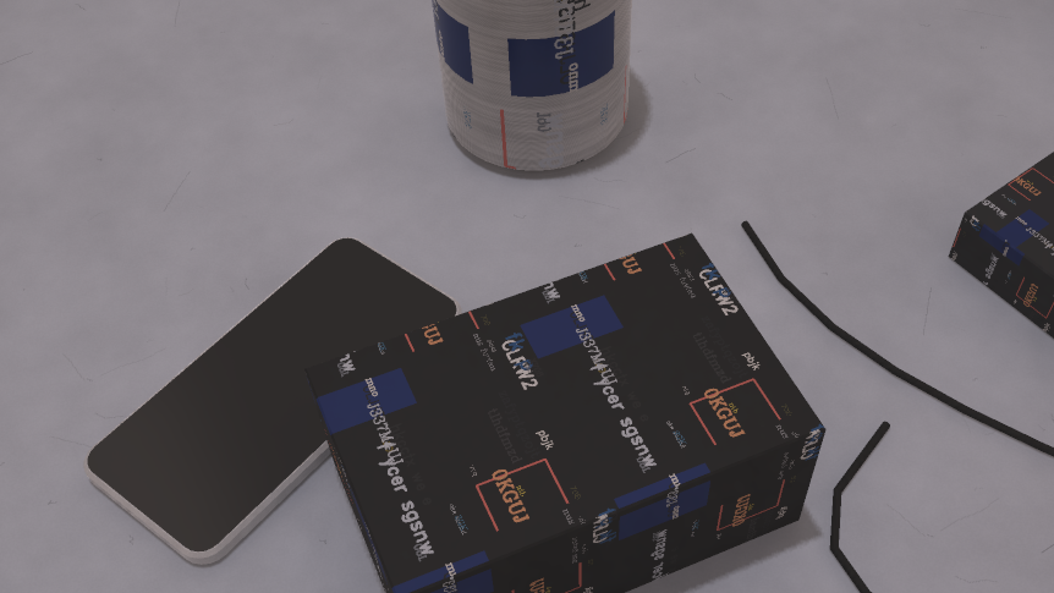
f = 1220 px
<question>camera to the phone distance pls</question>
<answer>49 cm</answer>
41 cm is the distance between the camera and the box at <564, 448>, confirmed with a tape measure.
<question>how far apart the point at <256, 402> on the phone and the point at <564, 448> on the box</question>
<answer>15 cm</answer>
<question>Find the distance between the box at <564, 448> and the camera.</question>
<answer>41 cm</answer>
